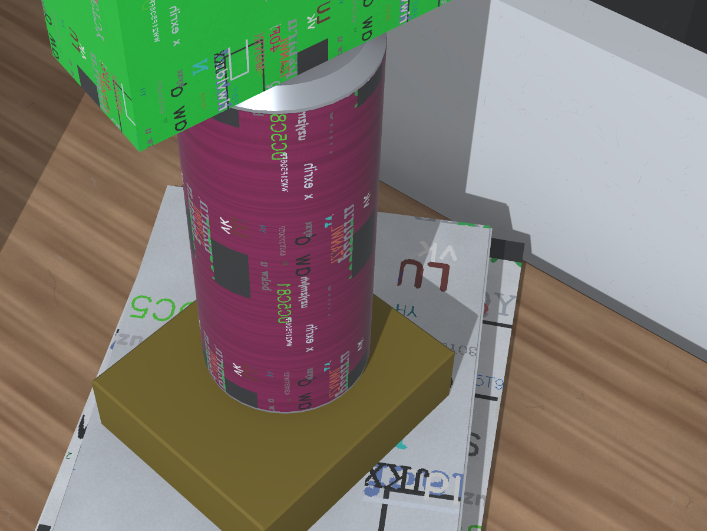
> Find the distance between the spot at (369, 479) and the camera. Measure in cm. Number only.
40.6
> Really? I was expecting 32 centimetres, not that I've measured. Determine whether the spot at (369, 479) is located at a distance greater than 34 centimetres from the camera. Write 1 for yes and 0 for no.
1
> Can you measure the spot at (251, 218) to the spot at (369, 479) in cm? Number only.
12.3
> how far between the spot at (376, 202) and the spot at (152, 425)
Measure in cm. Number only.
10.4
